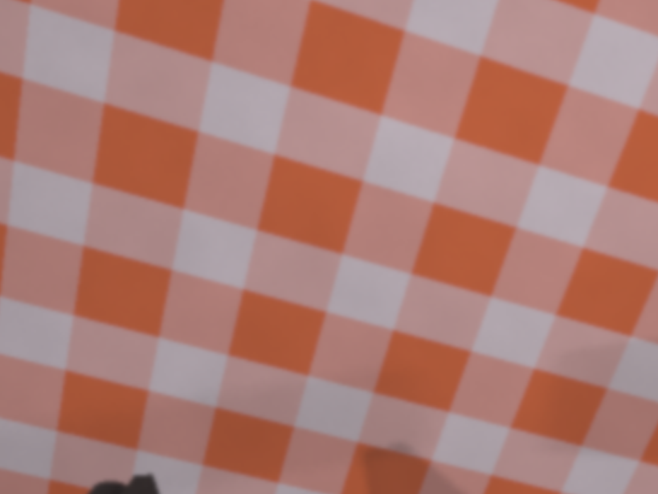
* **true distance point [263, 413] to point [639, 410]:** 6.2 cm
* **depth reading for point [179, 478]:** 15.5 cm
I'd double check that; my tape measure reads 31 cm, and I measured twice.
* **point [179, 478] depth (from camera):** 31 cm
